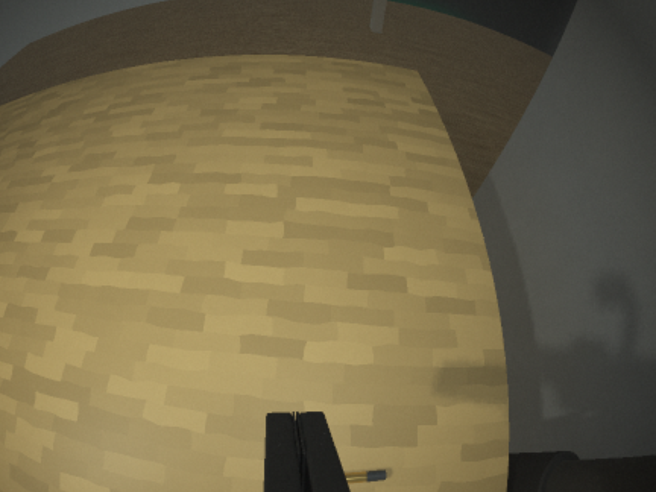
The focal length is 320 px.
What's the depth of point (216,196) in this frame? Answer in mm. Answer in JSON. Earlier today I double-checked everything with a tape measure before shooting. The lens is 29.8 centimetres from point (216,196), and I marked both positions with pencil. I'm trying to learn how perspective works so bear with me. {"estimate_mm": 298}
